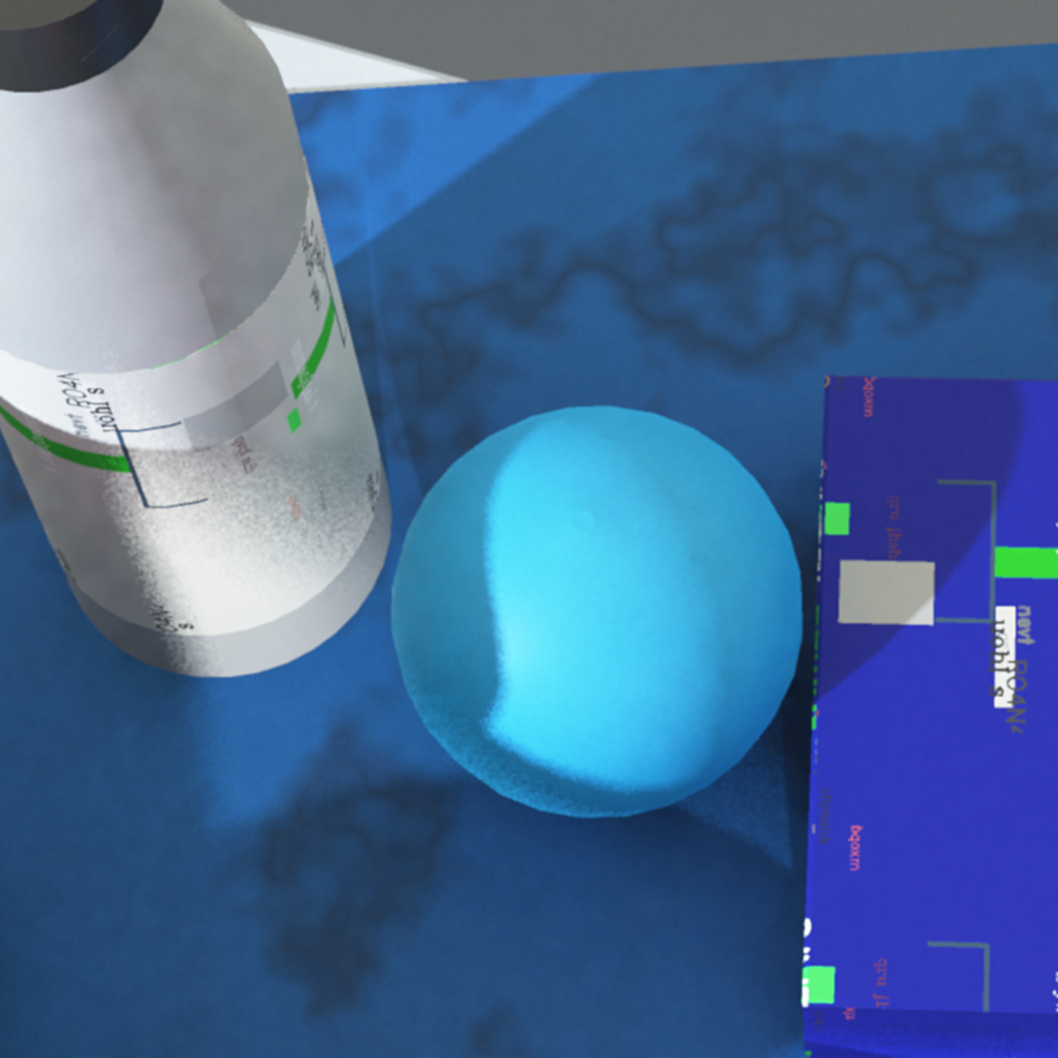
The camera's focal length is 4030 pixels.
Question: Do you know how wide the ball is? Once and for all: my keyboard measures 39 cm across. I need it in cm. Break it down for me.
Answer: Distance from the camera ~ 54.5 cm
Endpoints: (398, 661), (797, 561)
Size in the image = sqrt((797 - 398)**2 + (661 - 561)**2) = 411 px
Actual size = distance from the camera * size in the image / focal length = 54.5 * 411 / 4030 = 5.6 cm
